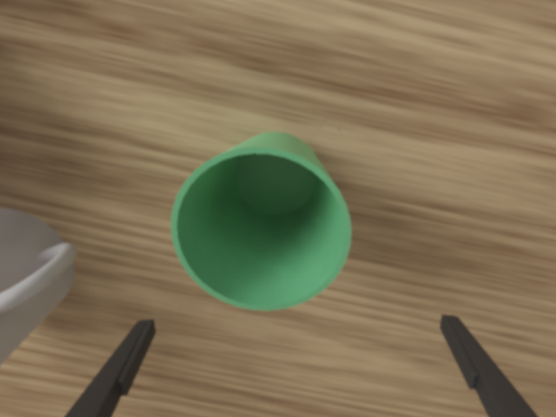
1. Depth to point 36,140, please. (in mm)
296 mm
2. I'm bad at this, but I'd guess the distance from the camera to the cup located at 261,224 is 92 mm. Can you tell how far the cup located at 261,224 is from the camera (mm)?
287 mm
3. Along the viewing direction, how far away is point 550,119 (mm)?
263 mm
